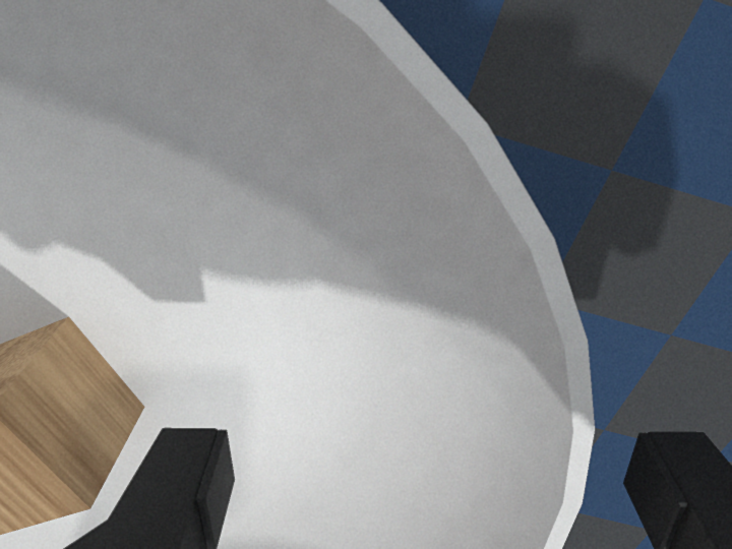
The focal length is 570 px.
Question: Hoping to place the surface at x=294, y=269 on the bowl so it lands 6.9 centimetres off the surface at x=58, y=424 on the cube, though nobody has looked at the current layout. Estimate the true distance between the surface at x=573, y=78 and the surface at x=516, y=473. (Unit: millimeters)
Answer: 69mm

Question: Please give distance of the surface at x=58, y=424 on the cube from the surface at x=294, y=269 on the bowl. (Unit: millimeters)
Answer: 54mm

